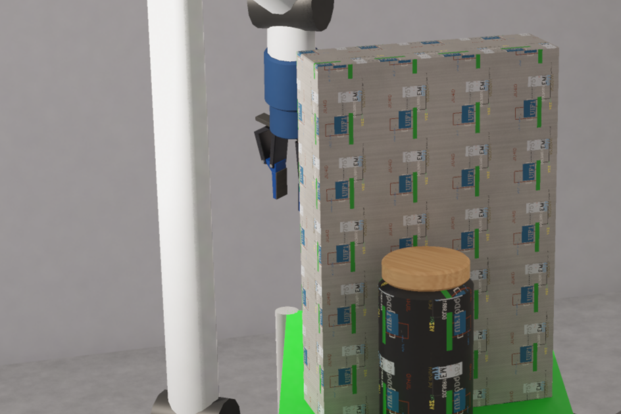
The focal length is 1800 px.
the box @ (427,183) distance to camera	1.4 meters
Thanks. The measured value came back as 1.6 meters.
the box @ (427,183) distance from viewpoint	1.6 meters
